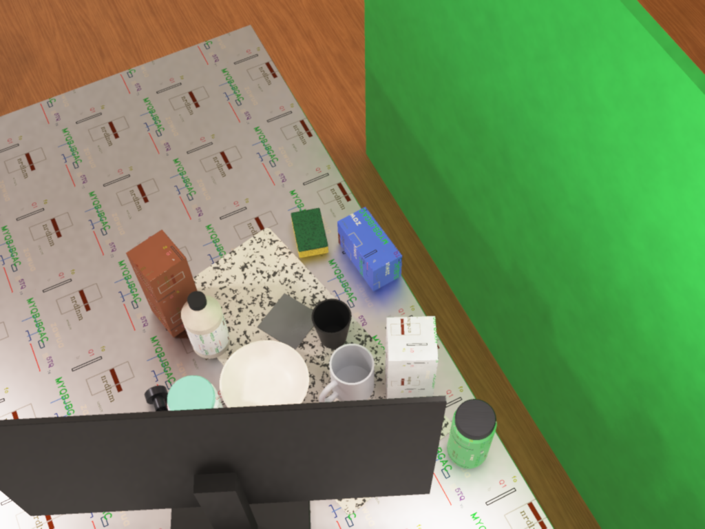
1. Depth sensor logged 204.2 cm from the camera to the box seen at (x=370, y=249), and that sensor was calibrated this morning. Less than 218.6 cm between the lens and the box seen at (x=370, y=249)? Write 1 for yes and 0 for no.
1
